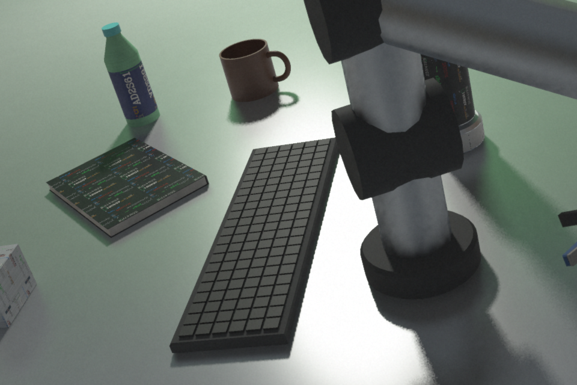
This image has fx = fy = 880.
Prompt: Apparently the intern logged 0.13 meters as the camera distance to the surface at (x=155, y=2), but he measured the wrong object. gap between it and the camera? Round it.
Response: The z-distance from the camera to the surface at (x=155, y=2) is 2.2 meters.

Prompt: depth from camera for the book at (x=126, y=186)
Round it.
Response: The z-distance from the camera to the book at (x=126, y=186) is 1.3 meters.

